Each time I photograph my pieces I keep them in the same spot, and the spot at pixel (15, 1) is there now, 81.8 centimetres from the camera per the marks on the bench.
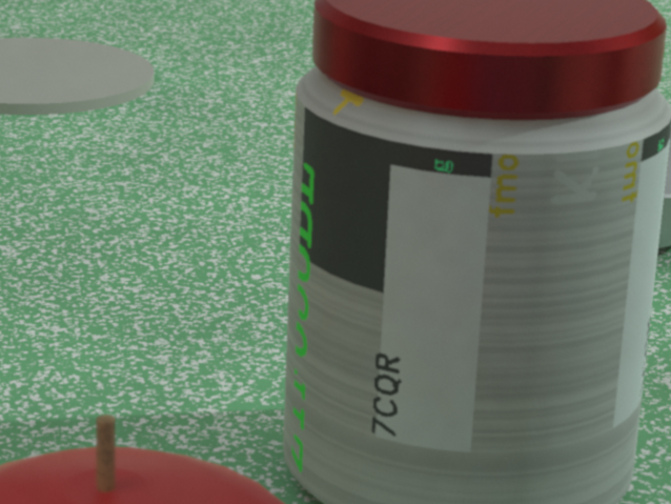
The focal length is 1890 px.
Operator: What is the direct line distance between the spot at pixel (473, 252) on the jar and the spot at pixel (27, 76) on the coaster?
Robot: ~36.8 centimetres.
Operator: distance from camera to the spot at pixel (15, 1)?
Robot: 81.8 centimetres.
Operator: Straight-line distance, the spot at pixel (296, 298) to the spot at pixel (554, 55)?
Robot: ~7.9 centimetres.
